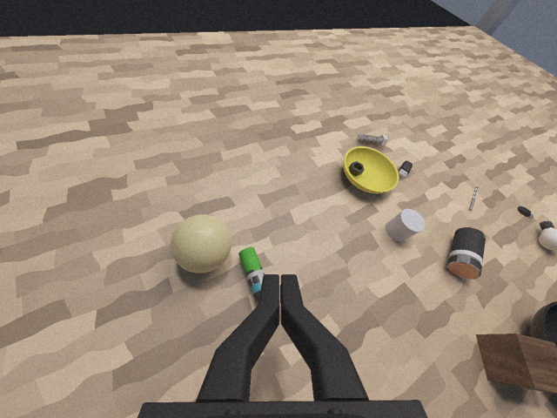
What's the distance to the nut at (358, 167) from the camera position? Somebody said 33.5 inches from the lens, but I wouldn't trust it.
Around 13.5 inches.
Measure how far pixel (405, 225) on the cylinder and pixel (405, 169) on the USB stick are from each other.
Around 5.2 inches.
